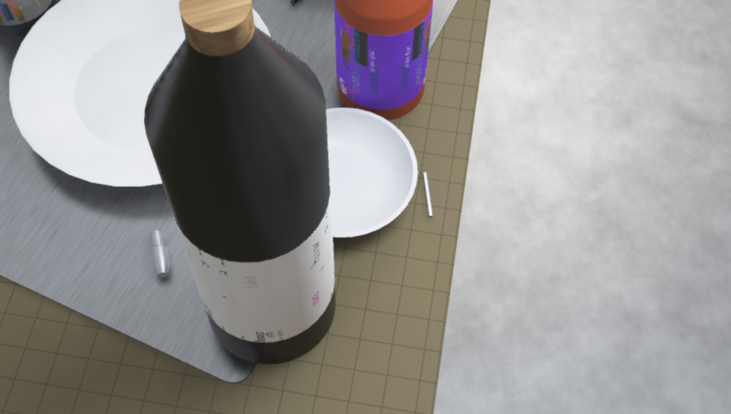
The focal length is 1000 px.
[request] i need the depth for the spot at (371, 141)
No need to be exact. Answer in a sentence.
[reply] The camera sees the spot at (371, 141) at a depth of 74 centimetres.
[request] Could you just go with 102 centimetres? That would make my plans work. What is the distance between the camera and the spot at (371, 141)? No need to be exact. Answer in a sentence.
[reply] Relative to the camera, the spot at (371, 141) sits at a depth of 74 centimetres.
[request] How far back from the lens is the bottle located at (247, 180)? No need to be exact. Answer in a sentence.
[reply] In camera coordinates, the bottle located at (247, 180) has a depth of 46 centimetres.
